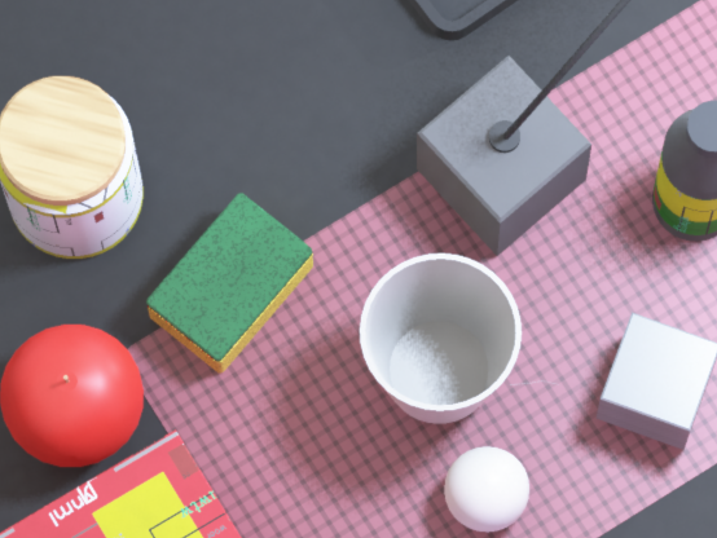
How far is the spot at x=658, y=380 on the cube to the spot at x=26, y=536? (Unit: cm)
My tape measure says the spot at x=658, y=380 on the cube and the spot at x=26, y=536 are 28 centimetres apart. I'll go with the given 28 centimetres.
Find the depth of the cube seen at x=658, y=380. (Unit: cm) The camera is 187 centimetres from the cube seen at x=658, y=380.
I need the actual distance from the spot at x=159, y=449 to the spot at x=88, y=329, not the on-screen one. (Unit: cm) I get 8 centimetres.
